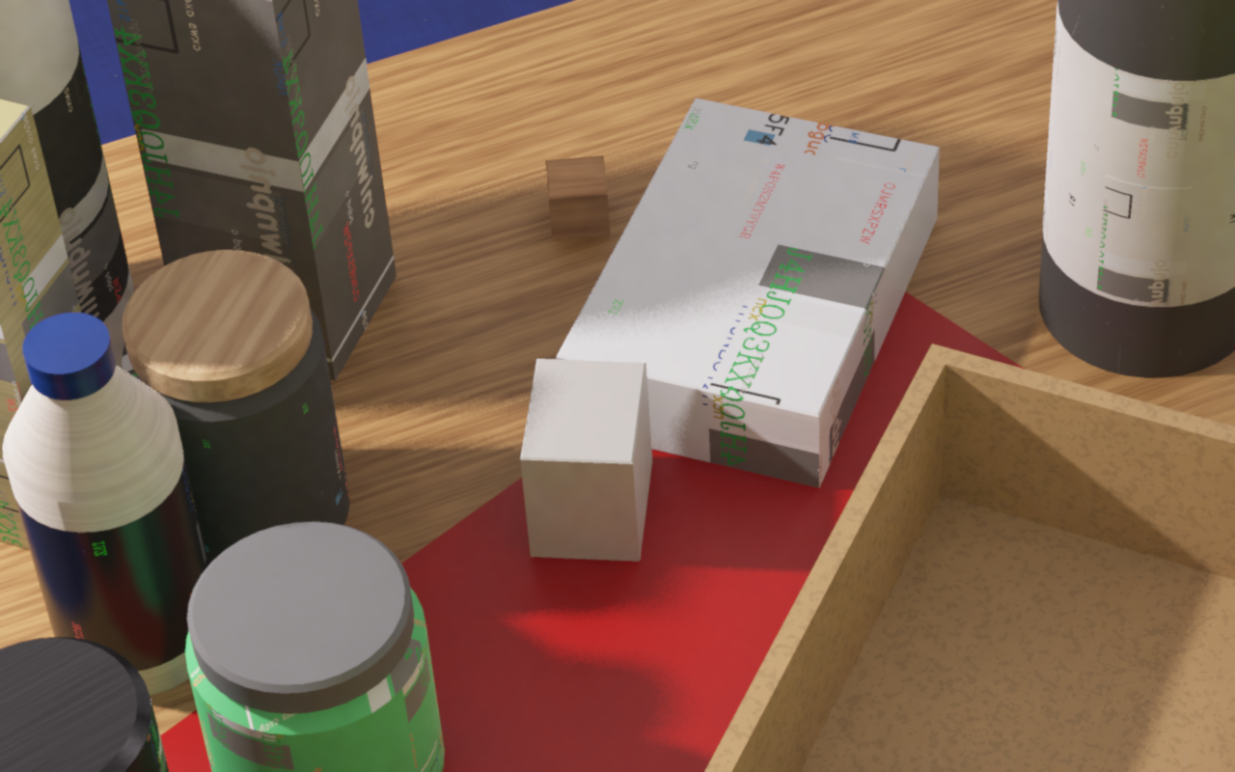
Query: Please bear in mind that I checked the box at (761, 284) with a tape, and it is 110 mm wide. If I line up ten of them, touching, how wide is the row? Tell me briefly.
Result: It works out to 1100 mm.
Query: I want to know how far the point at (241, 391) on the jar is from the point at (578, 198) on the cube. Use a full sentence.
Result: The 3D distance between the point at (241, 391) on the jar and the point at (578, 198) on the cube comes to 227 mm.
